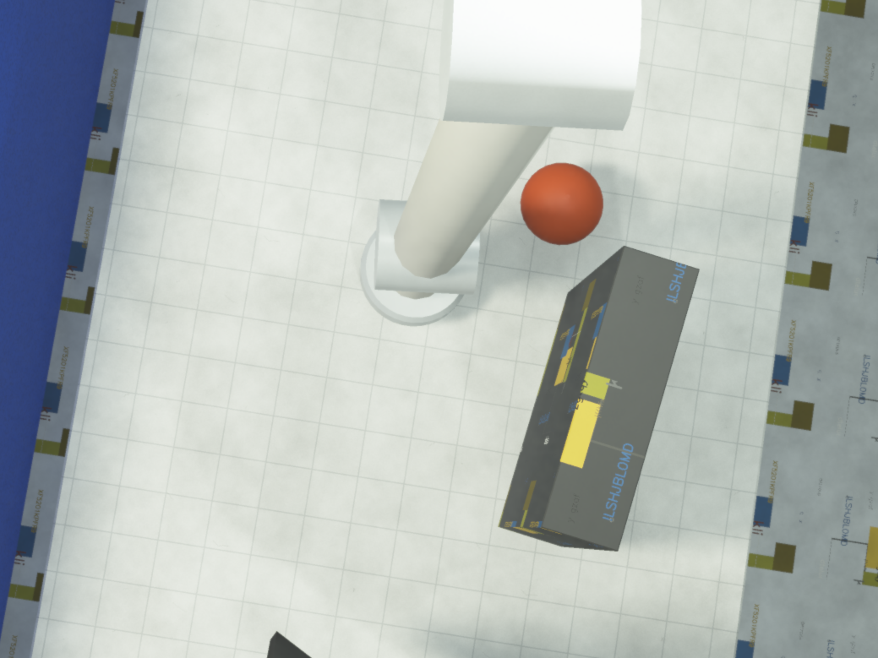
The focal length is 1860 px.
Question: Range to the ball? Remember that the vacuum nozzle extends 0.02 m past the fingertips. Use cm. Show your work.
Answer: Real size ≈ 6.5 cm
Opposite edges: (520, 203), (602, 203)
Size in the image = 602 - 520 = 82 px
Distance = focal length × real size / size in the image = 1860 × 6.5 / 82 = 147.4 cm
